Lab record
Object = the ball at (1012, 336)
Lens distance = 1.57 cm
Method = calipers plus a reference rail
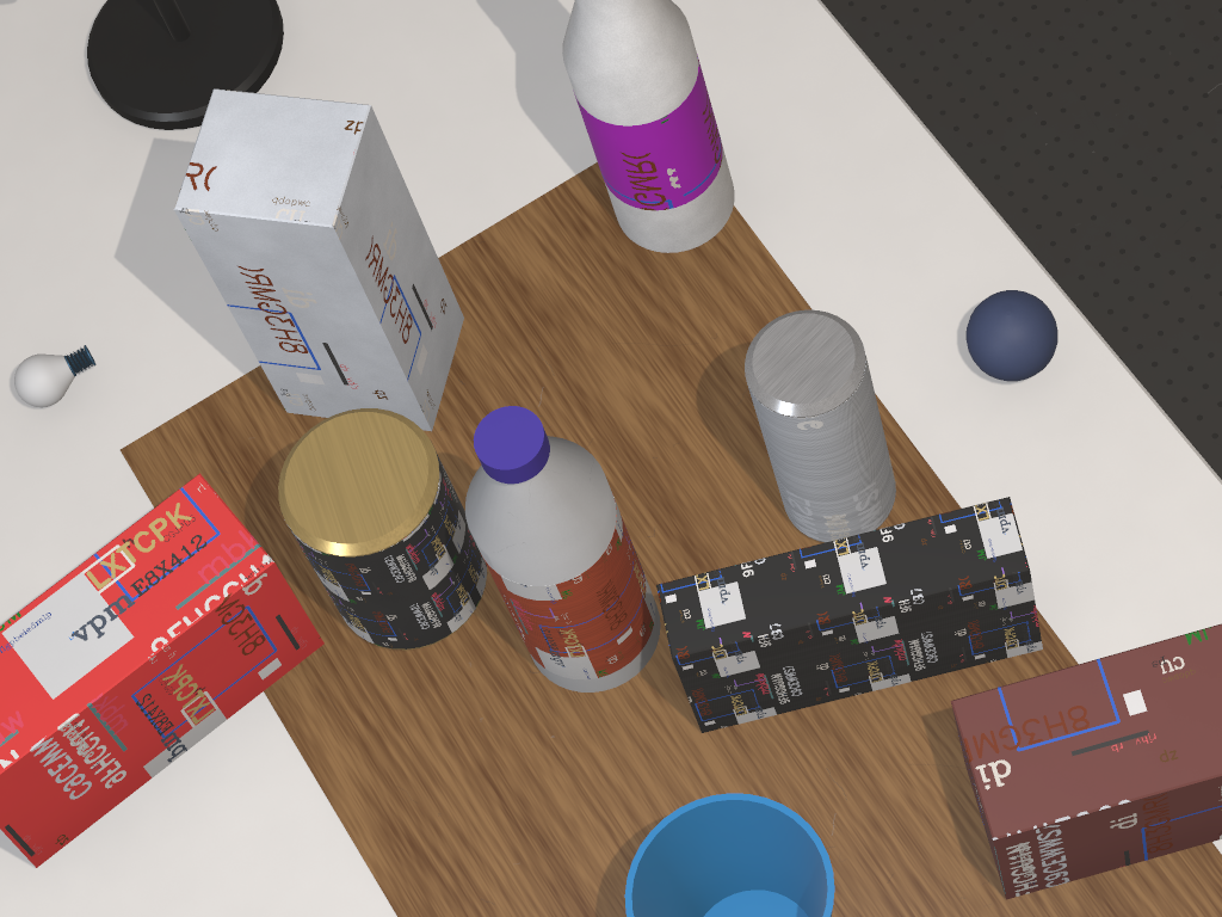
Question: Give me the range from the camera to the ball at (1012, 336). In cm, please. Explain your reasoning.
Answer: 1.57 cm can't be right, so I'll go by the picture.
True span ≈ 4.2 cm
Edges: (967, 335), (1057, 335)
Span in the image = 1057 - 967 = 90 px
Focal length ≈ 3390 px
Depth = focal length × true span / span in the image = 3390 × 4.2 / 90 = 158.2 cm
